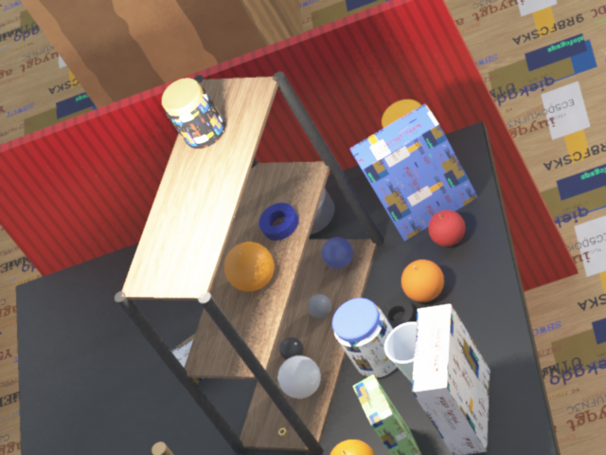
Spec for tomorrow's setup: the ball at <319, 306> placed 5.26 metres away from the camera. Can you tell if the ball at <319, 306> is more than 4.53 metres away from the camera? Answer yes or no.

No

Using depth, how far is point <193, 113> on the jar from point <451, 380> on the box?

Around 0.59 metres.

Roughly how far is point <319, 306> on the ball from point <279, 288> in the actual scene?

Just about 0.22 metres.

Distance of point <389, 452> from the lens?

3.64 metres from the camera.

